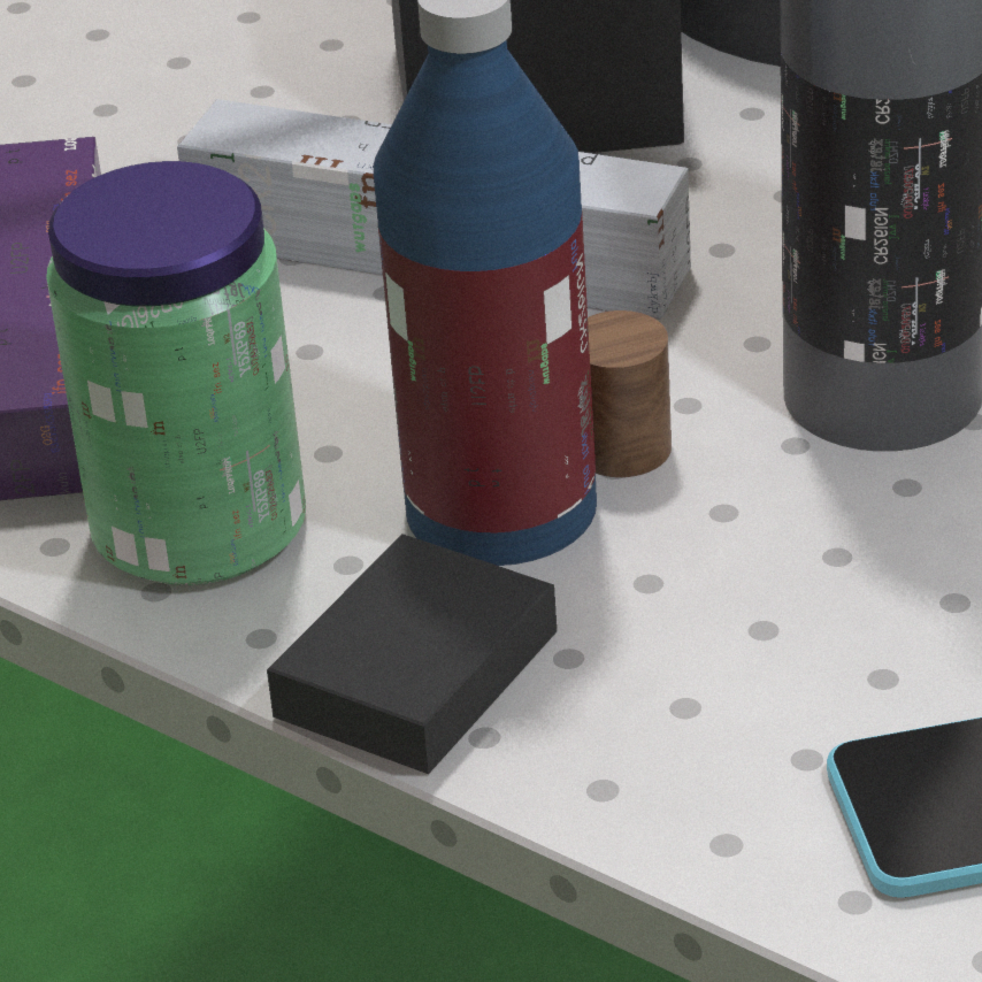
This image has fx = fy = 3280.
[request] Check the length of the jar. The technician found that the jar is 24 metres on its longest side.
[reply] I think there's been a mix-up: it looks like 0.148 metres, not 24 metres.
